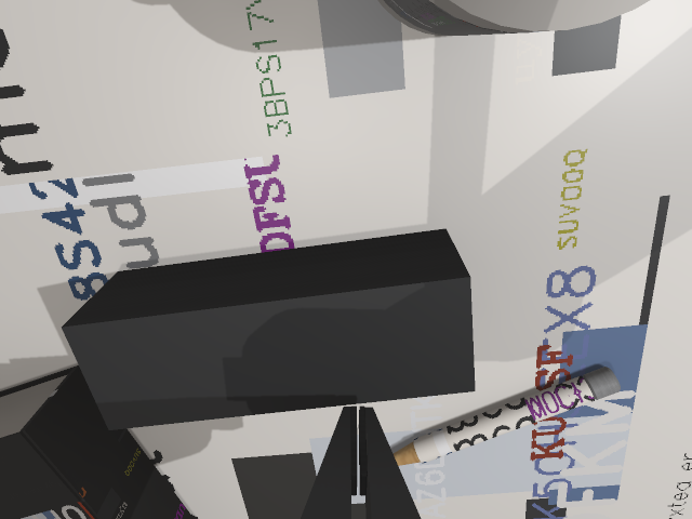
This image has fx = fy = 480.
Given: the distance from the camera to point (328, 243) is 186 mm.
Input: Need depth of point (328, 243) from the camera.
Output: 186 mm
